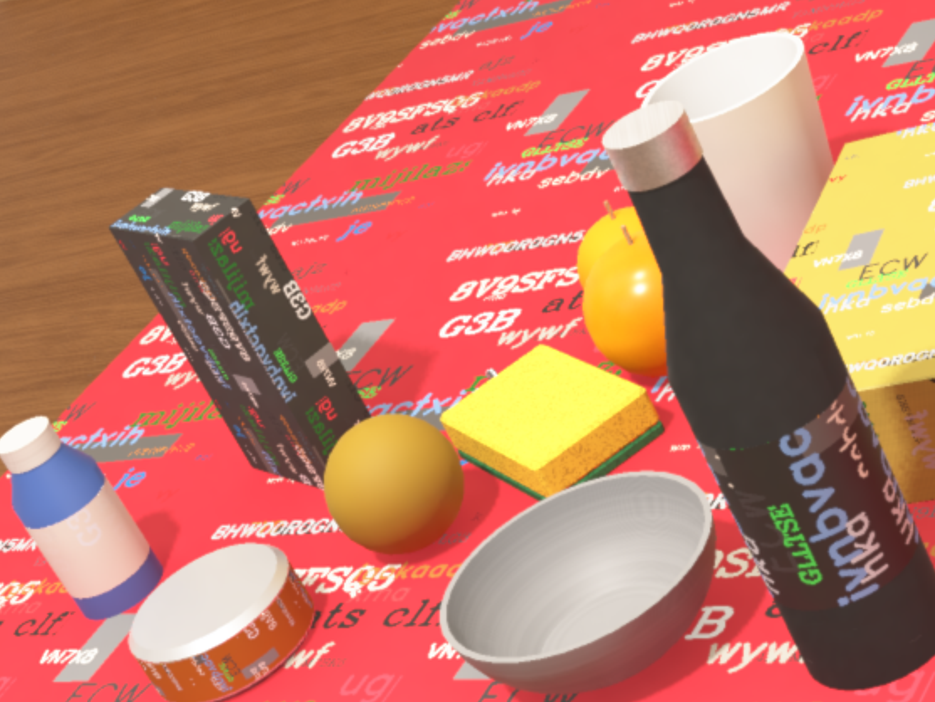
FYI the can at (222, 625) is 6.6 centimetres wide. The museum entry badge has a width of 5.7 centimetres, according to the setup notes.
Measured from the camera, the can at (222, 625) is 85.1 centimetres away.
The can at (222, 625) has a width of 6.6 centimetres.
